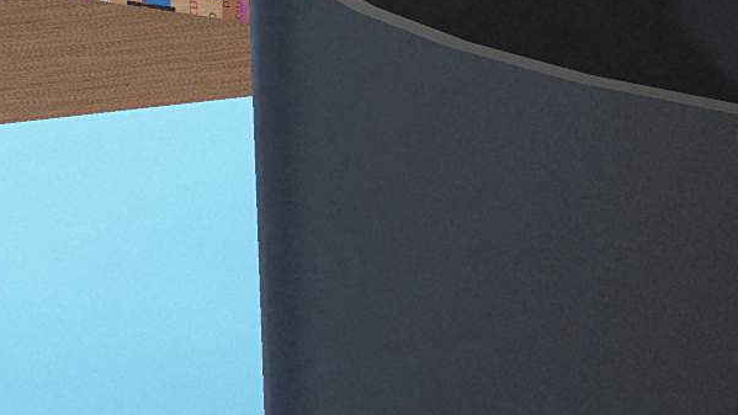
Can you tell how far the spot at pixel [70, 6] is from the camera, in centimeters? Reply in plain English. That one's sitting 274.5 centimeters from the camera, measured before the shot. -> The spot at pixel [70, 6] sits 274.5 centimeters from the camera.
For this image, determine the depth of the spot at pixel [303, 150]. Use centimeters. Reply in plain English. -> In camera coordinates, the spot at pixel [303, 150] has a depth of 22.5 centimeters.
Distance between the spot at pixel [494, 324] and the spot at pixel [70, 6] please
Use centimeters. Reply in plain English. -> Going straight from the spot at pixel [494, 324] to the spot at pixel [70, 6] covers 260.1 centimeters.
